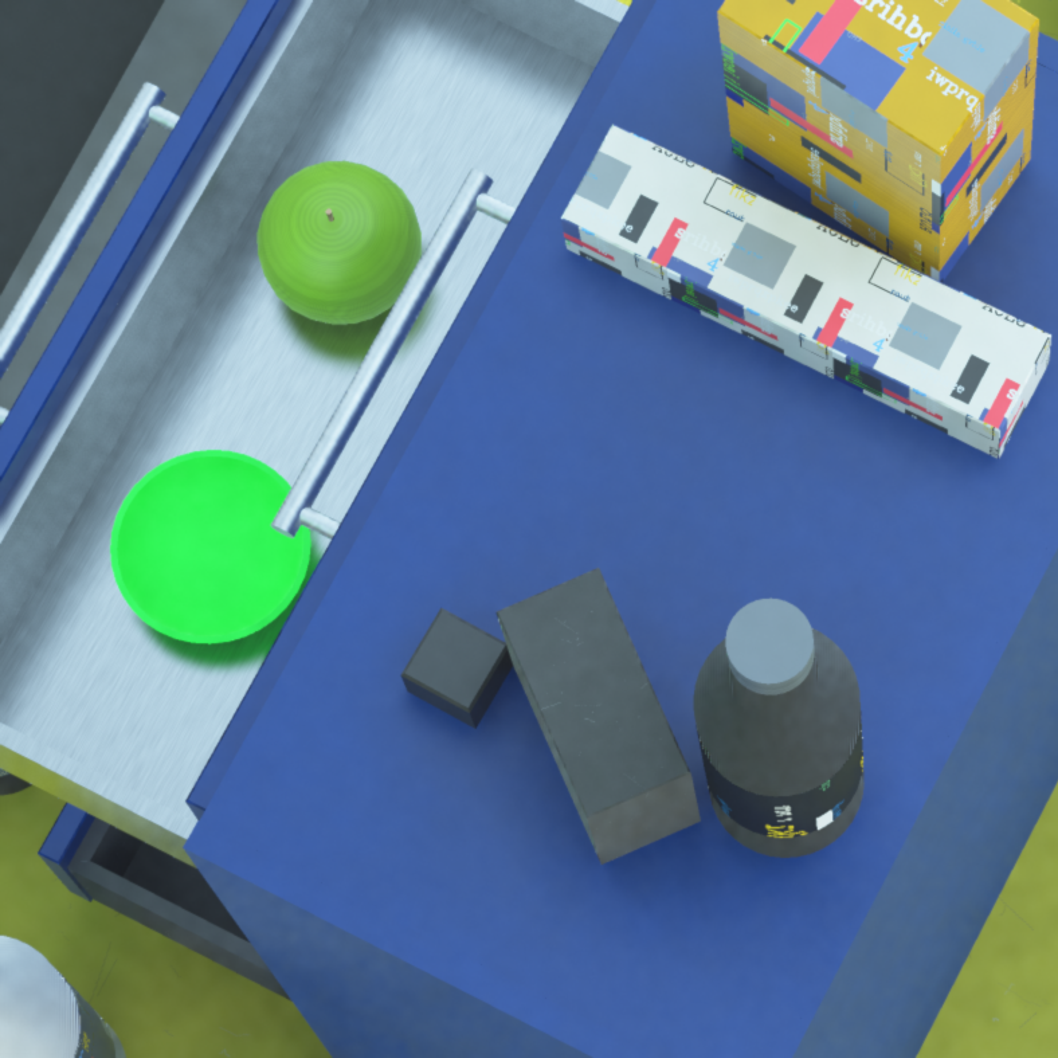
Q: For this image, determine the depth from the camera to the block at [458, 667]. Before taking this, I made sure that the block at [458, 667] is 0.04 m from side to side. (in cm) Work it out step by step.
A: Physical size = 4.0 cm (your figure)
Edge pixels: (419, 645), (497, 690)
Apparent size = √((497 - 419)² + (690 - 645)²) = 90 px
Focal length ≈ 5120 px
Depth = focal length · physical size / apparent size = 5120 · 4.0 / 90 = 227.6 cm
